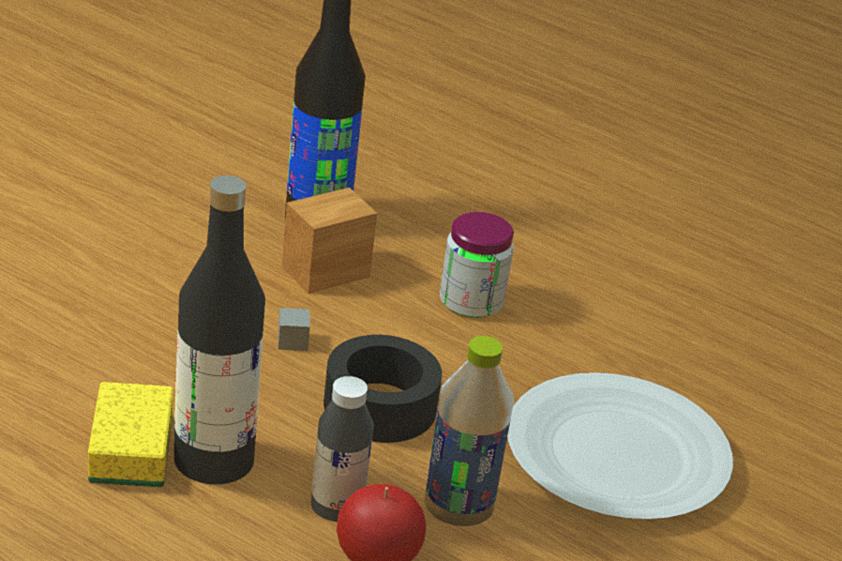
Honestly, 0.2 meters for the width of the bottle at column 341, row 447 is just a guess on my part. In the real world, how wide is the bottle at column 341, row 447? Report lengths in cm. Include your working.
Depth ≈ 154.7 cm
Endpoints: (316, 446), (370, 452)
Size in pixels = √((370 − 316)² + (452 − 446)²) = 54 px
Focal length ≈ 1730 px
Physical size = depth × size in pixels / focal length = 154.7 × 54 / 1730 = 4.8 cm
